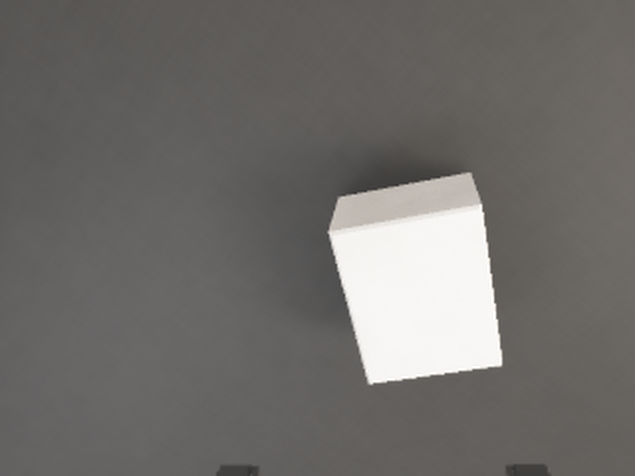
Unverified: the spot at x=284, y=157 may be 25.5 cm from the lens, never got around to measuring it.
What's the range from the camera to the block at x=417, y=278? Its depth is about 18 cm.
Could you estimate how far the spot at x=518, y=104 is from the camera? Depth: 18.9 cm.
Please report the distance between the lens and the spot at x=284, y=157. Roughly 20.7 cm.
